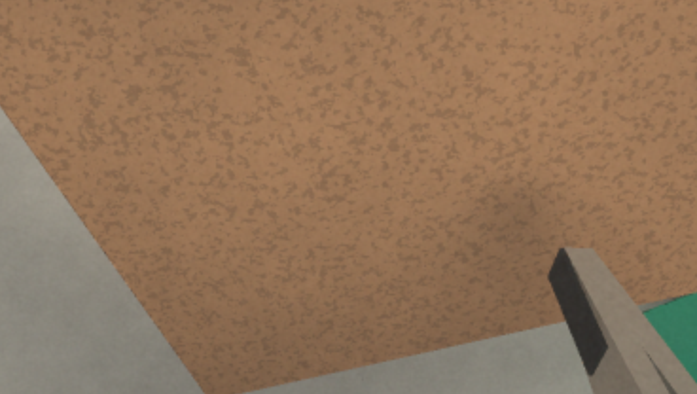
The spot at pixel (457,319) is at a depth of 15.5 cm.
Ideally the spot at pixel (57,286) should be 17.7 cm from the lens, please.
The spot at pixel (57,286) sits 17.2 cm from the camera.
